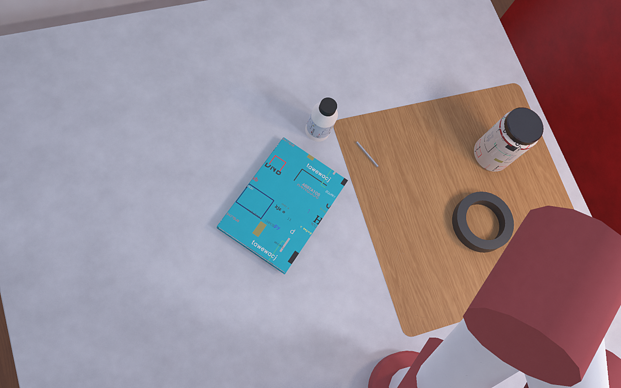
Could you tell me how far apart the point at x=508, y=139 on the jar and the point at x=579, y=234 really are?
65.8 centimetres.
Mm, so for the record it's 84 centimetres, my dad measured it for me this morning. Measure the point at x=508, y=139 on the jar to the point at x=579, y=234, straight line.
84 centimetres.
